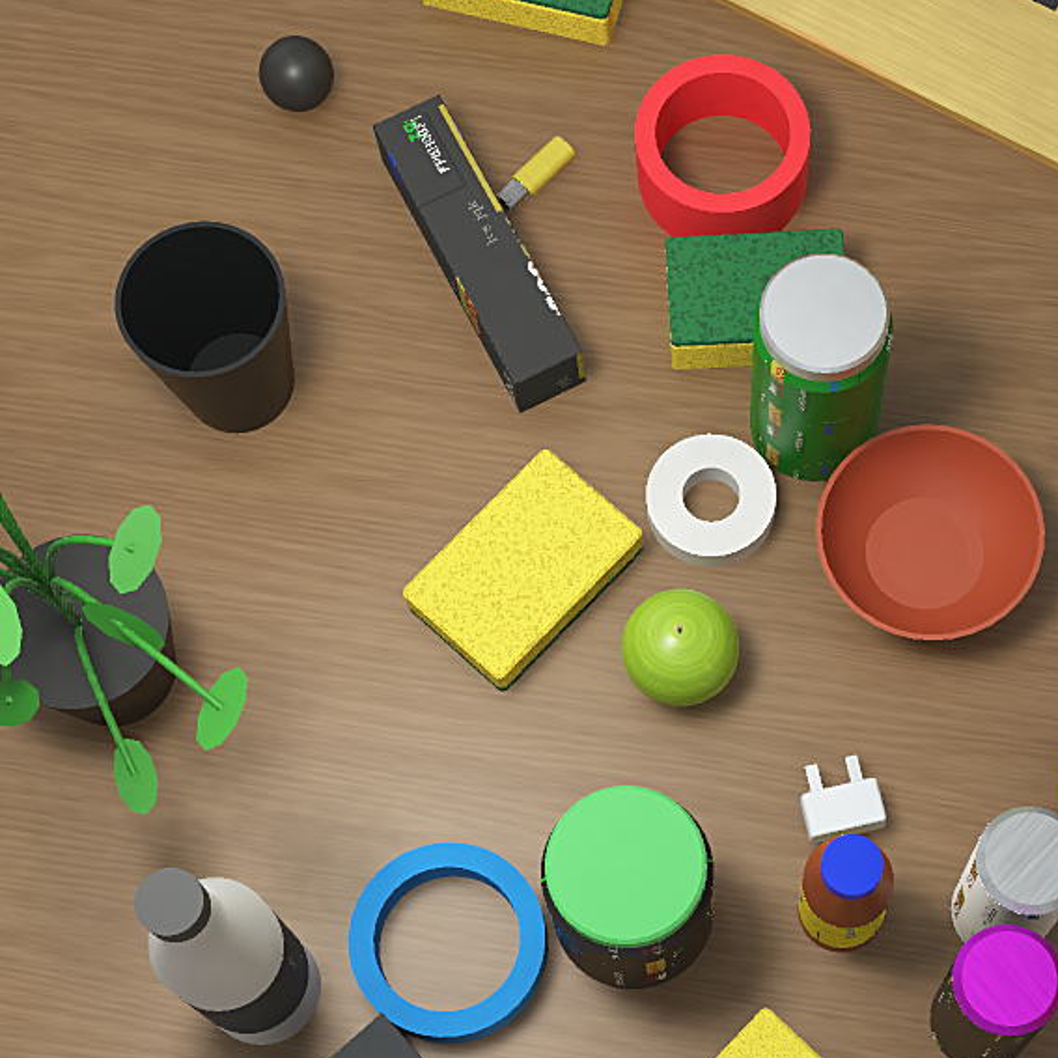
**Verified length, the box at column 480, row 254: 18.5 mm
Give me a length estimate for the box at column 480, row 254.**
That 18.5 mm doesn't fit this picture. I'd estimate 18.5 cm.

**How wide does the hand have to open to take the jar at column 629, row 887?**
It measures about 8.3 cm.

